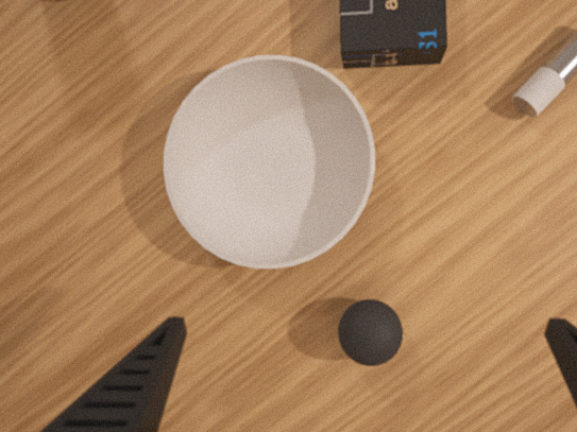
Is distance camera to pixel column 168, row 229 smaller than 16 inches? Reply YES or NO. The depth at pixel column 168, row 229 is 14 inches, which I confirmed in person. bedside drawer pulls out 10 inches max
YES
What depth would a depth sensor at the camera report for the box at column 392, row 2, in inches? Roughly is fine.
12 inches
